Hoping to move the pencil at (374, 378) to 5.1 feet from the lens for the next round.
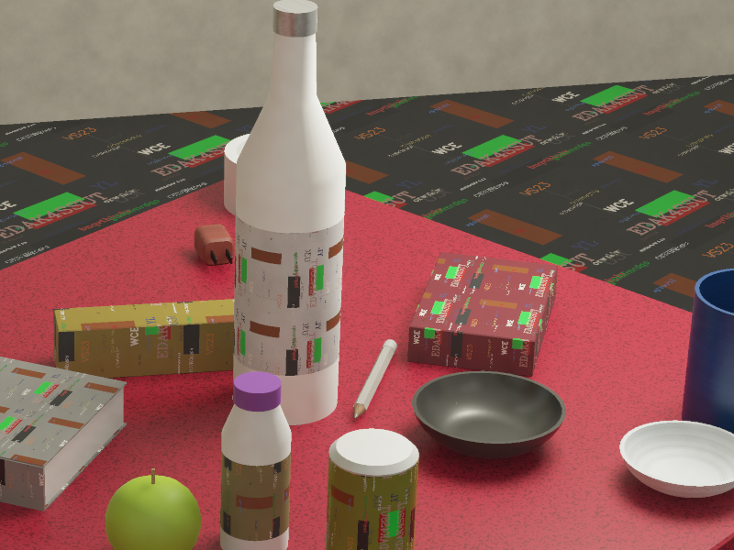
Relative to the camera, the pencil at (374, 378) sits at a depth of 5.8 feet.
